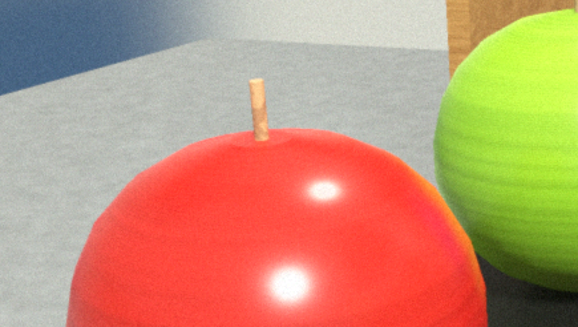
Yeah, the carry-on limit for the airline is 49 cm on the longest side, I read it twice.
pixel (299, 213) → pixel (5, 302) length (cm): 286.4
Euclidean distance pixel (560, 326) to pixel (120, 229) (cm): 13.4
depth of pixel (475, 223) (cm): 31.2
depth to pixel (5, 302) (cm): 297.8
